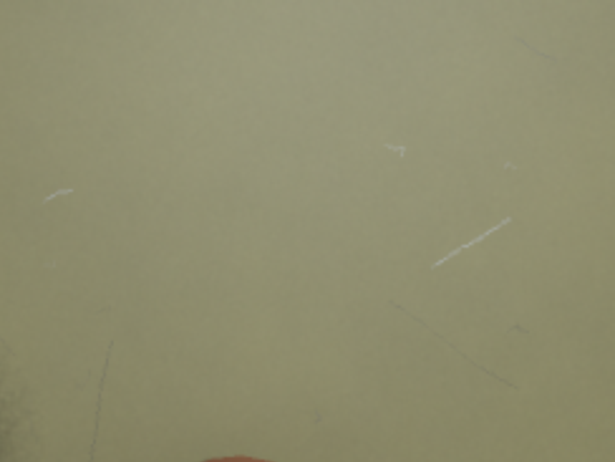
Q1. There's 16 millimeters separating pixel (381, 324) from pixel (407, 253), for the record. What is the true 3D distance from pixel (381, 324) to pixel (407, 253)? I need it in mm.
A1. 16 millimeters

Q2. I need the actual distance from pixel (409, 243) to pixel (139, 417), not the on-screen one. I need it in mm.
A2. approx. 68 millimeters

